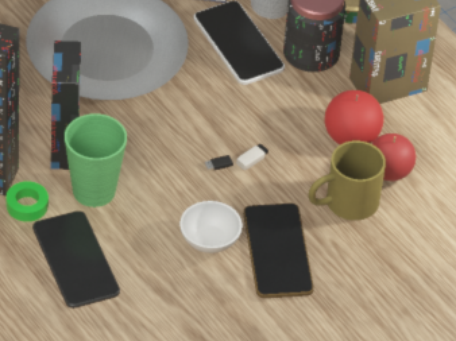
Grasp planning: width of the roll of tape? 0.05 m
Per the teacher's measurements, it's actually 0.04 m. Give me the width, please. 0.04 m
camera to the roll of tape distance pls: 2.71 m
